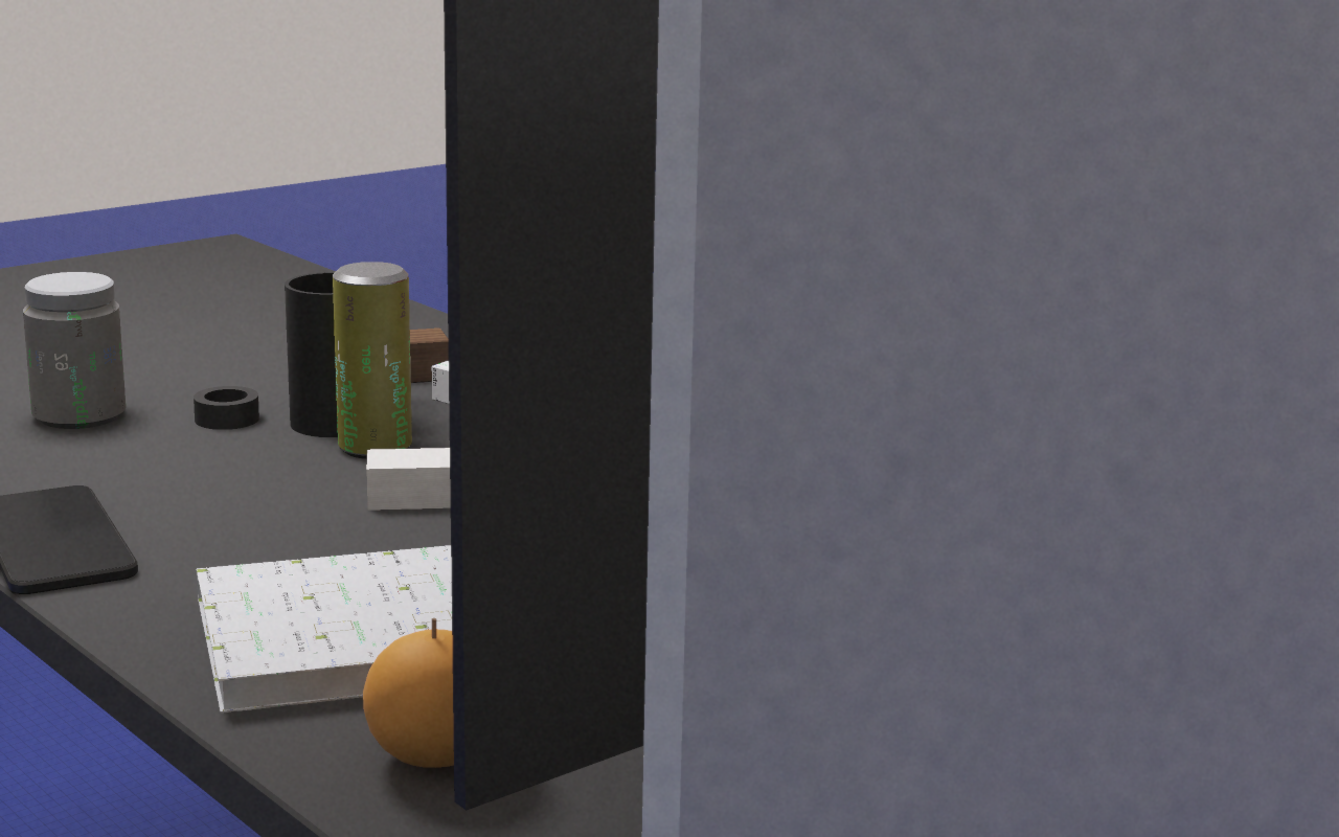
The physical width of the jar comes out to 0.07 meters.
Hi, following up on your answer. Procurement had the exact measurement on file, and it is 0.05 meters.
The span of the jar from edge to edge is 0.05 meters.
